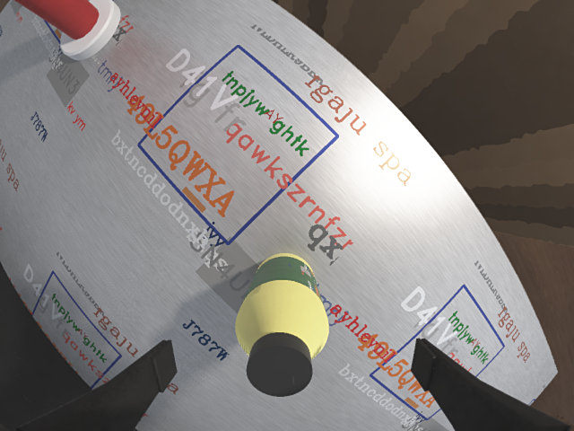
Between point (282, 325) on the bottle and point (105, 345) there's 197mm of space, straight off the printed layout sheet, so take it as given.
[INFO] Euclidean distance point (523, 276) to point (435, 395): 995mm.
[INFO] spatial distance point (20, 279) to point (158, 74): 249mm.
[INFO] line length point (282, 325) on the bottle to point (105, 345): 197mm.
